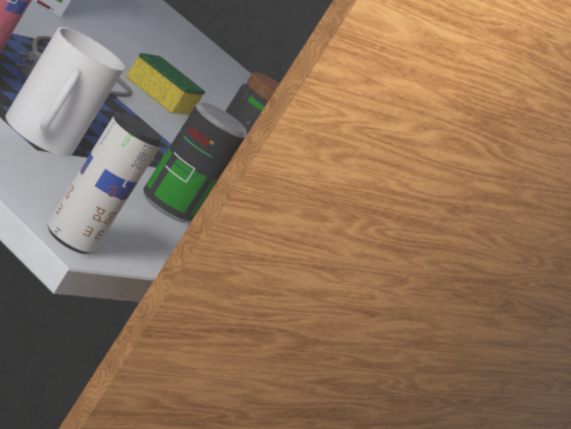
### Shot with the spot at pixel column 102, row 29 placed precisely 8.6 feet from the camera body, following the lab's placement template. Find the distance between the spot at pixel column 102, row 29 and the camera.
The depth is 8.6 feet.

